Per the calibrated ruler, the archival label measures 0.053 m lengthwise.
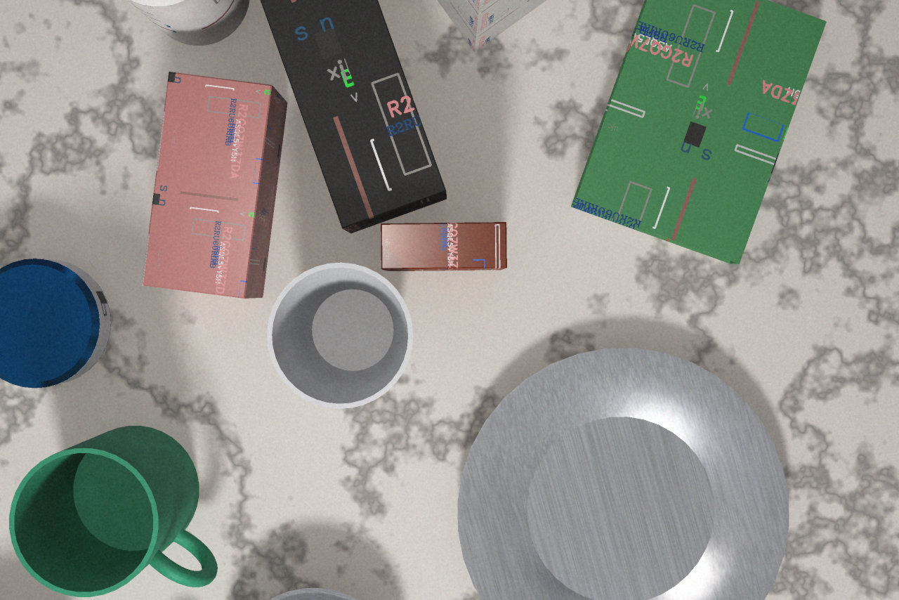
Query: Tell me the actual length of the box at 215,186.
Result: 0.133 m
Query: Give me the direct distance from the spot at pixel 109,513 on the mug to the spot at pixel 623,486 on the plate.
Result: 0.35 m
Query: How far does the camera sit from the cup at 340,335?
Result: 0.814 m
